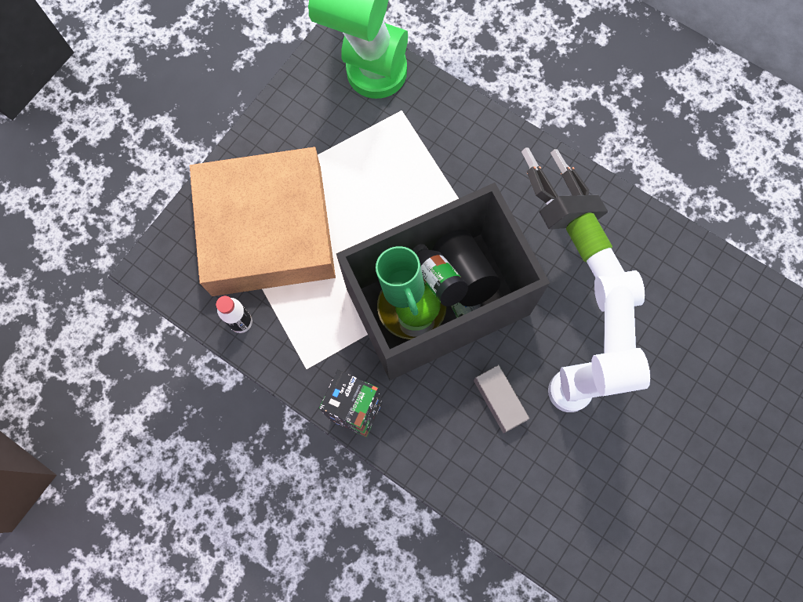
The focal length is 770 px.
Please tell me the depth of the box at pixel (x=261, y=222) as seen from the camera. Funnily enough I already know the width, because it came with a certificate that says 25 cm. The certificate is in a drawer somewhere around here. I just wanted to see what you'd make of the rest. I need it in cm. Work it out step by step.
True span = 25.0 cm (your figure)
Opposite edges: (195, 231), (326, 212)
Apparent span = √((326 − 195)² + (231 − 212)²) = 132 px
Depth = focal length × true span ÷ apparent span = 770 × 25.0 ÷ 132 = 145.8 cm
